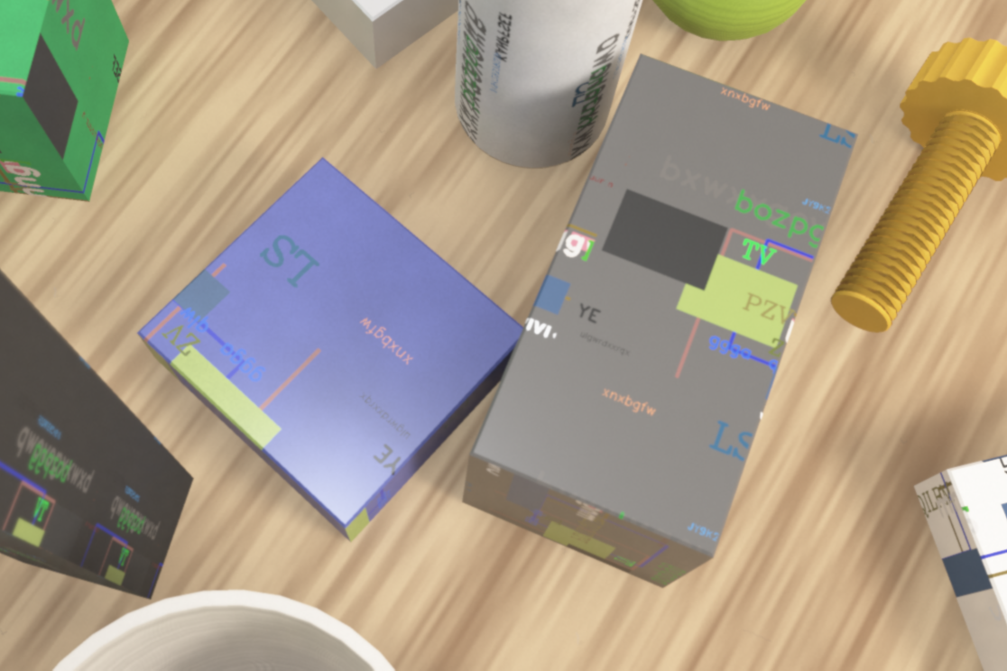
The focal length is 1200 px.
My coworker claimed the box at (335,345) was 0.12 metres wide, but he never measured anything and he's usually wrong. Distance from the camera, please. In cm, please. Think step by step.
Real size ≈ 8.8 cm
Edges: (233, 242), (444, 441)
Size in the image = √((444 − 233)² + (441 − 242)²) = 290 px
Depth = focal length × real size ÷ size in the image = 1200 × 8.8 ÷ 290 = 36.4 cm
